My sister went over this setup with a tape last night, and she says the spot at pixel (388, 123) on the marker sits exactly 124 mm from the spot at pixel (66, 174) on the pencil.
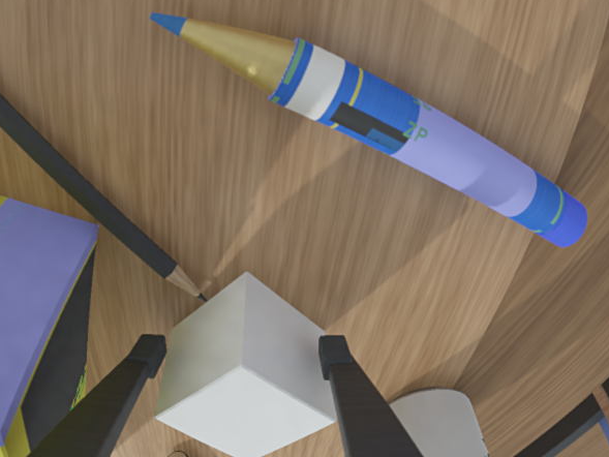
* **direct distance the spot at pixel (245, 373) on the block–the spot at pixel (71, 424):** 66 mm
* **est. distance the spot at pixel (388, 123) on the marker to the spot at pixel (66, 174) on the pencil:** 124 mm
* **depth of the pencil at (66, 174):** 159 mm
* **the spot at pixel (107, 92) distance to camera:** 151 mm
